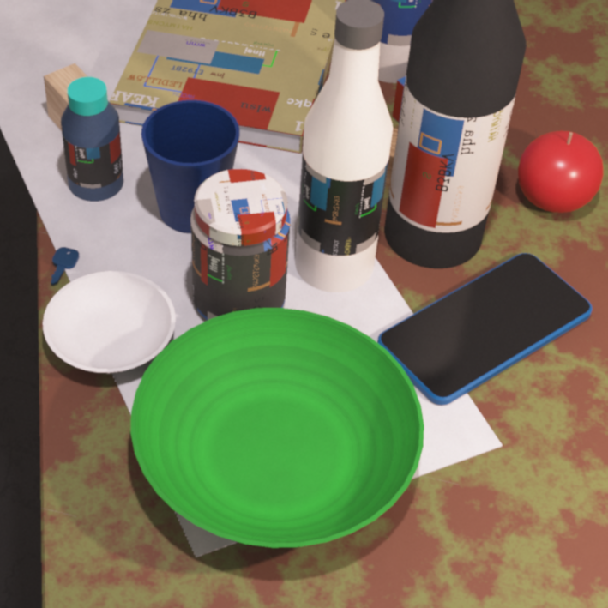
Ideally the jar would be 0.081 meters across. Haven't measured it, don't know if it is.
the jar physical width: 0.067 meters
